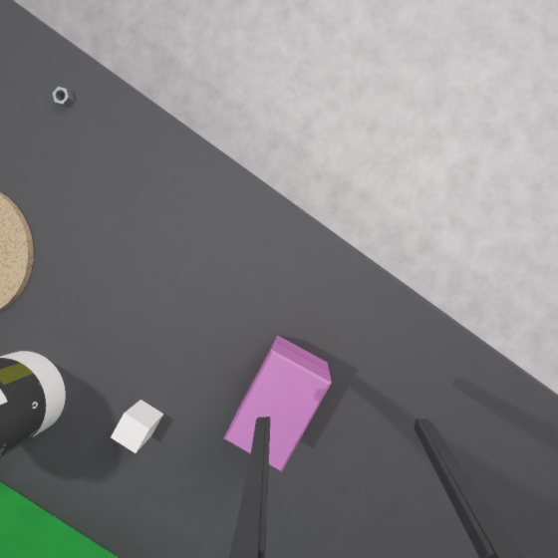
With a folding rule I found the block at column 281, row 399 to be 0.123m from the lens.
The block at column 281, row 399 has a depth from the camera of 0.123m.
